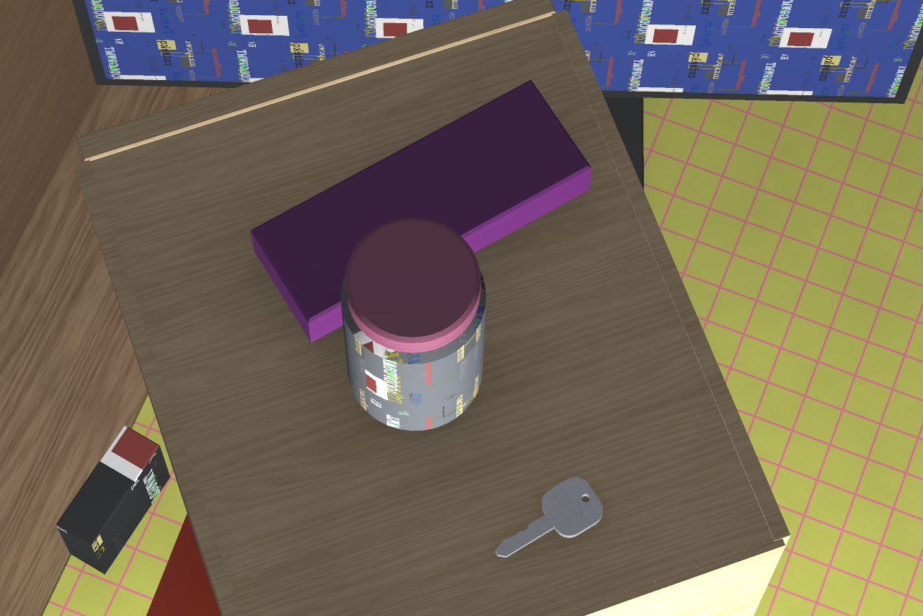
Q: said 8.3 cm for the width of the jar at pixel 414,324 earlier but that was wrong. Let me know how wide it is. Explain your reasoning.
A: Depth ≈ 104.3 cm
Opposite edges: (343, 324), (484, 324)
Size in pixels = 484 - 343 = 141 px
Focal length ≈ 2430 px
Actual size = depth * size in pixels / focal length = 104.3 * 141 / 2430 = 6.1 cm
